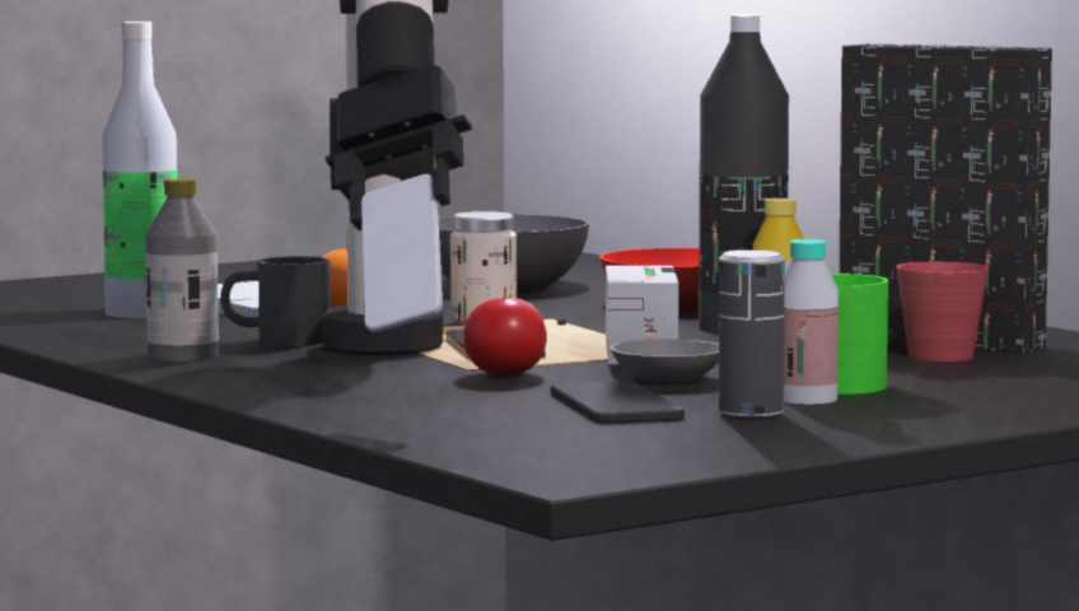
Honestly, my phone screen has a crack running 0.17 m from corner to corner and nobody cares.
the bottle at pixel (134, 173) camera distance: 2.92 m
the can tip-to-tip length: 0.14 m
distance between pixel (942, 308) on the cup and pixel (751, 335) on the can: 0.37 m
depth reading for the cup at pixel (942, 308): 2.62 m
